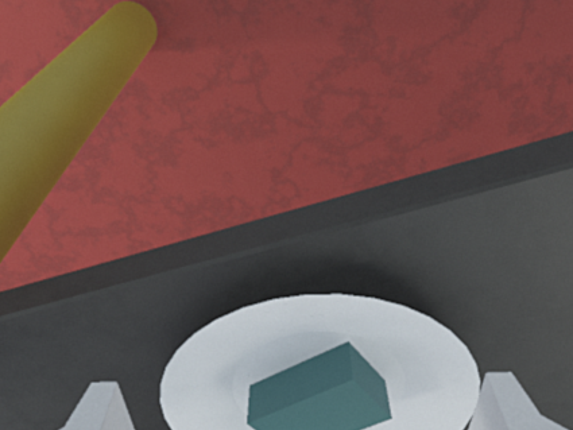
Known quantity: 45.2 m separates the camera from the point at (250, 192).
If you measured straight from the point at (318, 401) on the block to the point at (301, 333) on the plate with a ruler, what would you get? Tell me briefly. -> Around 1.5 inches.
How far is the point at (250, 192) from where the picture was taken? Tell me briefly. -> That 45.2 m doesn't fit this picture. I'd estimate 45.2 inches.
